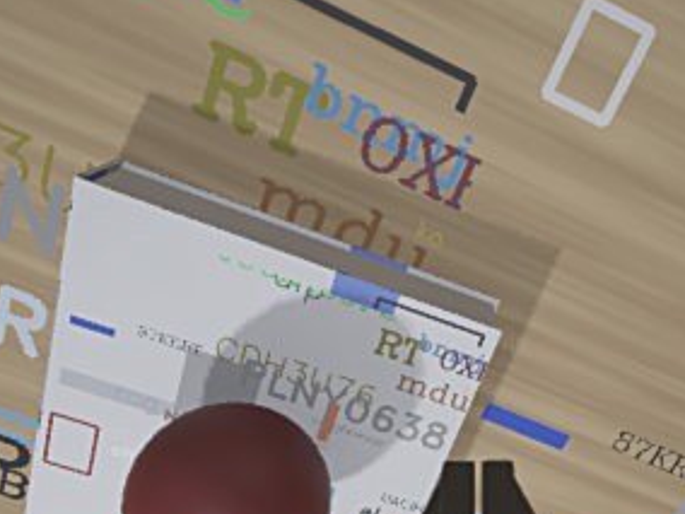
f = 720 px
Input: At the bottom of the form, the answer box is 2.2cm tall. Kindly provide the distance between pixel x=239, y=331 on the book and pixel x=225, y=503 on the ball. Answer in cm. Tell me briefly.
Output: Going straight from pixel x=239, y=331 on the book to pixel x=225, y=503 on the ball covers 5.7cm.
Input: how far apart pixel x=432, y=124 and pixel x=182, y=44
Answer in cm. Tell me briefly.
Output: From pixel x=432, y=124 to pixel x=182, y=44 it is 7.4cm.
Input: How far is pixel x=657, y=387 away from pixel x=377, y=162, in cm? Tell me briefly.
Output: From pixel x=657, y=387 to pixel x=377, y=162 it is 12.1cm.
